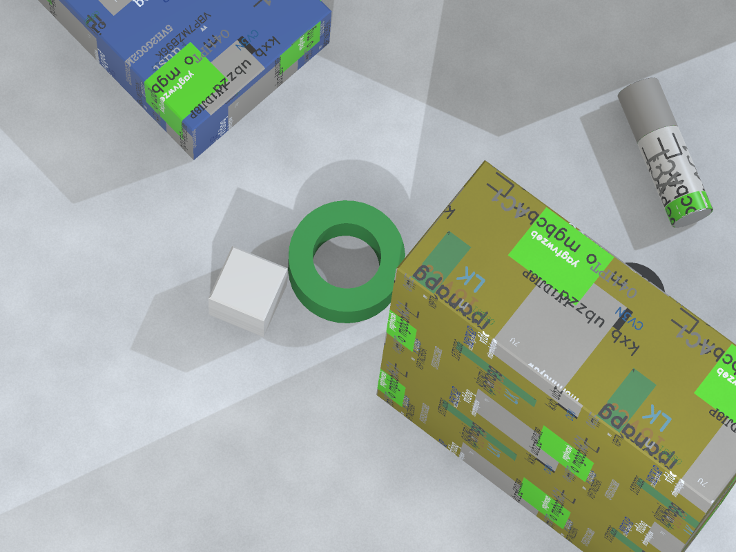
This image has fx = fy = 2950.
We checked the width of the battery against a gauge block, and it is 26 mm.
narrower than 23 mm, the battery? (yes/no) no
